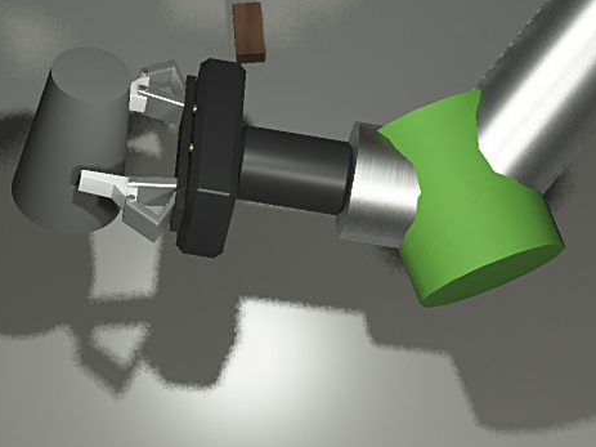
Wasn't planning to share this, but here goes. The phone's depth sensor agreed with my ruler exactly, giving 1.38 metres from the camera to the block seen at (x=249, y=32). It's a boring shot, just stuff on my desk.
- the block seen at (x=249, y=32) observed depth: 1.38 metres
